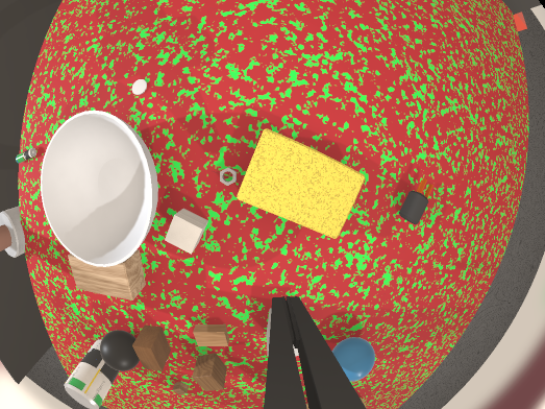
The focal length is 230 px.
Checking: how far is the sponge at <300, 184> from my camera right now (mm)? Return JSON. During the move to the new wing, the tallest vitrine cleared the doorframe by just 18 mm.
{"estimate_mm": 197}
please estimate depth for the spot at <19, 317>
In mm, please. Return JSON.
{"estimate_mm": 279}
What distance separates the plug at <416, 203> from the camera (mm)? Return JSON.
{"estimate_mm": 221}
